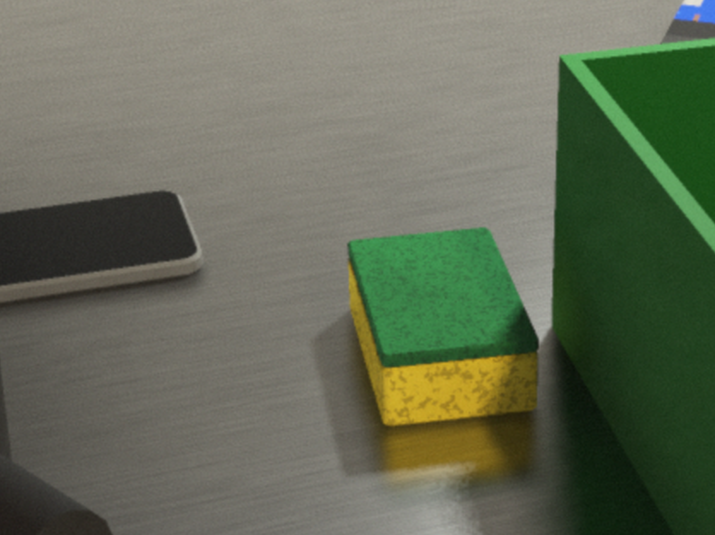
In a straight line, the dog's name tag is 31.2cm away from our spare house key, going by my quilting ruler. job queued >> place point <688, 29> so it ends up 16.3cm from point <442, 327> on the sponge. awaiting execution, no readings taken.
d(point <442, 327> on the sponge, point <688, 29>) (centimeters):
30.6
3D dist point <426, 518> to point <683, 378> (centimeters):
10.6
